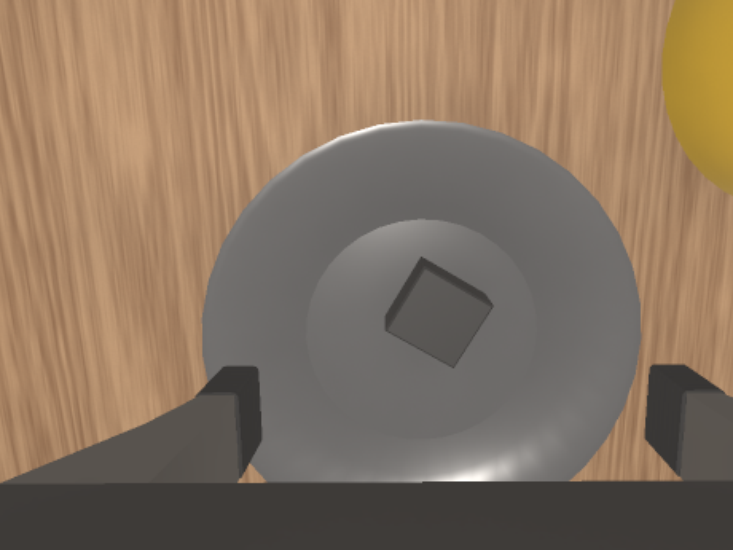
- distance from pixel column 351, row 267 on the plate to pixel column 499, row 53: 0.09 m.
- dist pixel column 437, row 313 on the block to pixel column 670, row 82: 0.12 m.
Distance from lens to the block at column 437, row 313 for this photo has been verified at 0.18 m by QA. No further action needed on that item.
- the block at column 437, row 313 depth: 0.18 m.
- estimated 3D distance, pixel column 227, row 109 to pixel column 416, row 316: 0.1 m.
